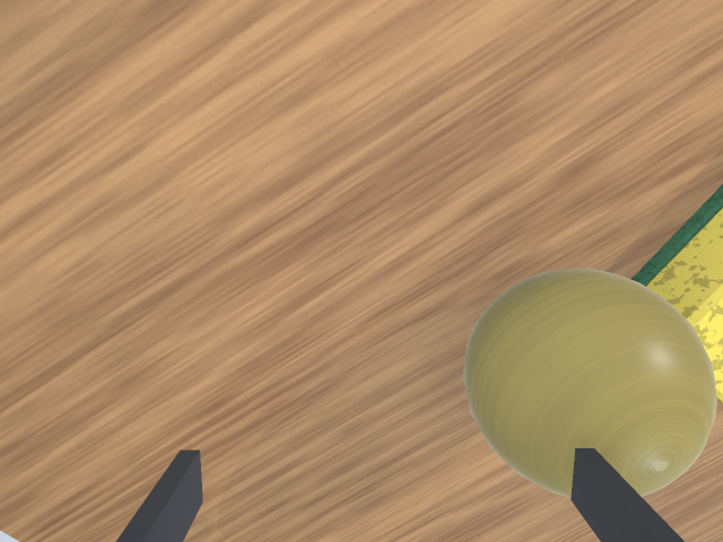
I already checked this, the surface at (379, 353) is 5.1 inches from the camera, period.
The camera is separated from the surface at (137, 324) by 4.5 inches.
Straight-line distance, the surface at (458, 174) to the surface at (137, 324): 3.5 inches.
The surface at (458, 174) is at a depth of 4.4 inches.
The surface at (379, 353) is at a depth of 5.1 inches.
